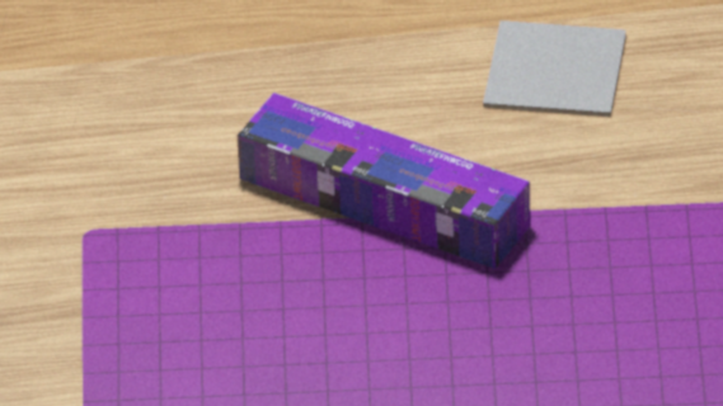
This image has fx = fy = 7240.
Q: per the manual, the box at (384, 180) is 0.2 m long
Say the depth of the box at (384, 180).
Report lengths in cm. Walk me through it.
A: Physical size ≈ 20.0 cm (your figure)
Edge pixels: (241, 129), (526, 230)
Size in the image = √((526 − 241)² + (230 − 129)²) = 302 px
Distance from the camera = focal length × physical size ÷ size in the image = 7240 × 20.0 ÷ 302 = 479.5 cm
